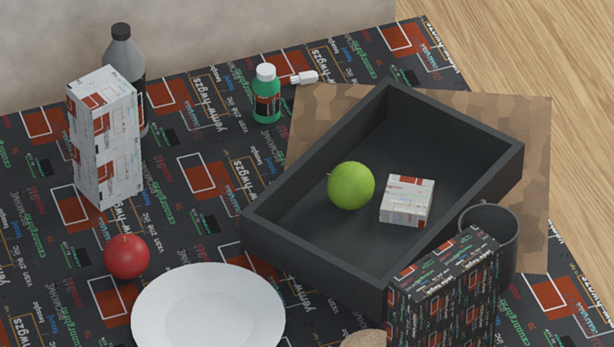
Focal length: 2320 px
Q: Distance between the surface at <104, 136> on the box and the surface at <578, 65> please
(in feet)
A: Approximately 5.8 feet
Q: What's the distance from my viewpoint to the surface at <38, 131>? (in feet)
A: Approximately 12.1 feet
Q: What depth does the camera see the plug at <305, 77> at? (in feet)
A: Approximately 12.3 feet
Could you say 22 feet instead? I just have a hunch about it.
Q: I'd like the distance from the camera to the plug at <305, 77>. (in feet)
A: Approximately 12.3 feet
